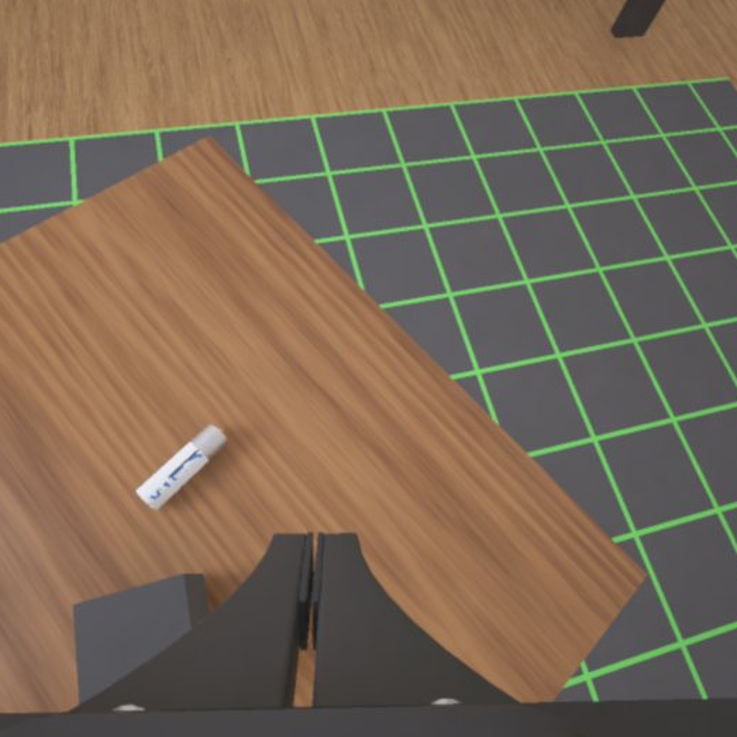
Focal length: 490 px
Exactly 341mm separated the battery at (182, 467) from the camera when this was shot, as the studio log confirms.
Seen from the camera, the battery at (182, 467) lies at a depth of 341mm.
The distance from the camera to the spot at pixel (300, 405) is 389mm.
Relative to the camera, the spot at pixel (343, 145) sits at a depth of 503mm.
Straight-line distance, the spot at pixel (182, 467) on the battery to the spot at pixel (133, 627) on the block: 106mm.
